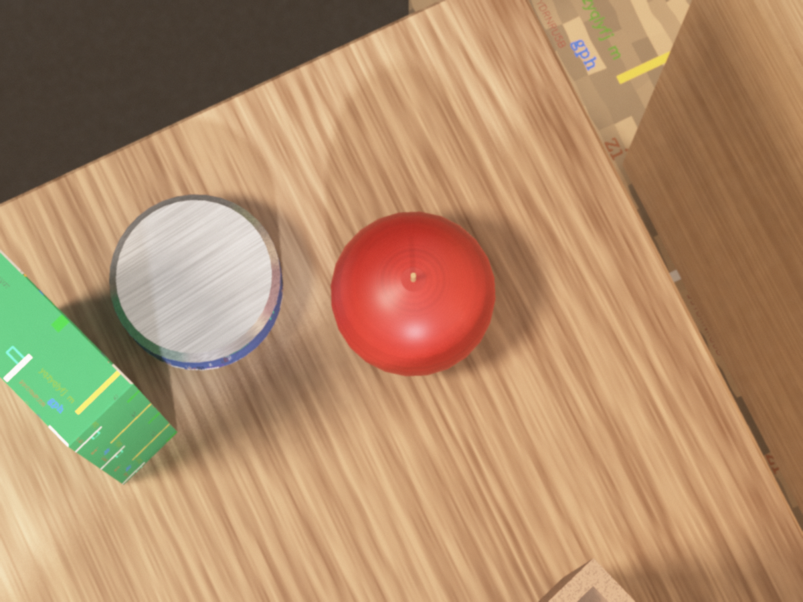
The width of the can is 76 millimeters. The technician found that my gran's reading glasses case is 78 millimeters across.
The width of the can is 76 millimeters.
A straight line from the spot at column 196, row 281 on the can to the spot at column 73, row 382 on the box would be 146 millimeters long.
